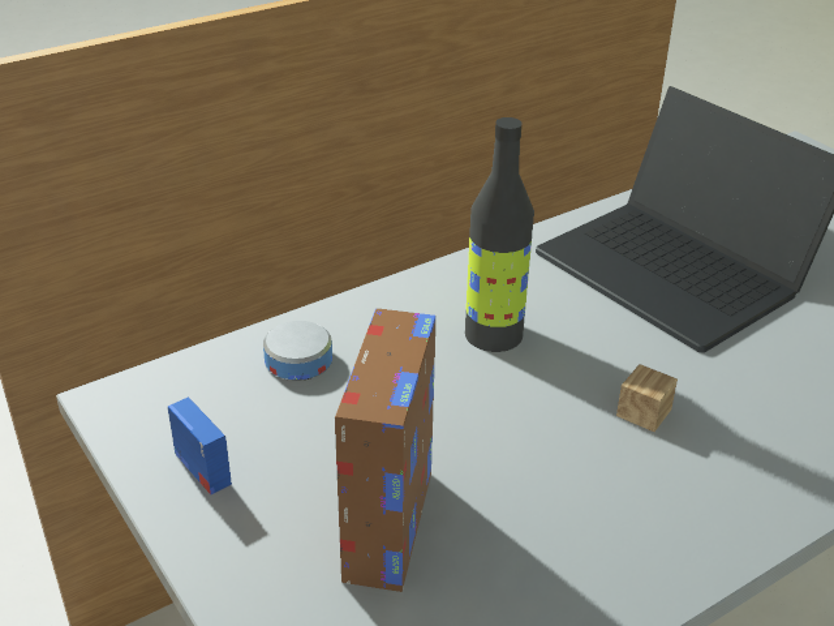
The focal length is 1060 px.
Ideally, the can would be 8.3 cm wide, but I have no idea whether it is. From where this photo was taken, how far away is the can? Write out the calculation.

True size ≈ 8.2 cm
Opposite edges: (263, 350), (331, 350)
Size in pixels = 331 - 263 = 68 px
Distance = focal length × true size / size in pixels = 1060 × 8.2 / 68 = 127.8 cm
